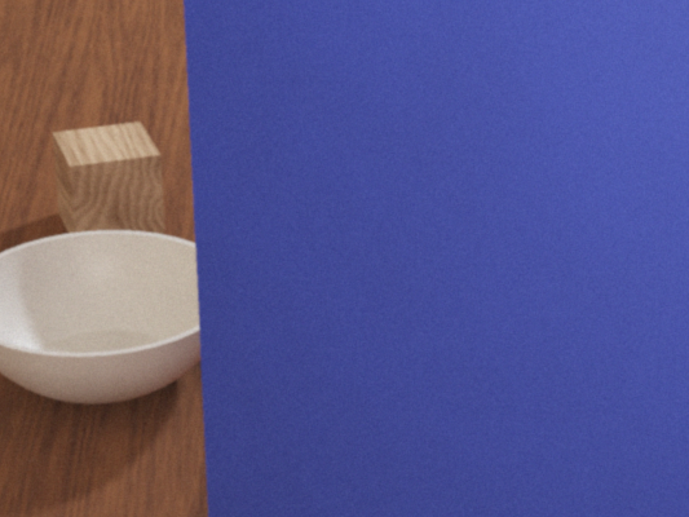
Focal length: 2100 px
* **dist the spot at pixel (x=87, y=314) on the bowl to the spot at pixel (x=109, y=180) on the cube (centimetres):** 9.9
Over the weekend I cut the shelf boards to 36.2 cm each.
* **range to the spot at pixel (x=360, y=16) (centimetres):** 45.5
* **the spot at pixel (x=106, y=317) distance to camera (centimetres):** 98.1
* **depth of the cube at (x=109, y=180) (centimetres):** 105.5
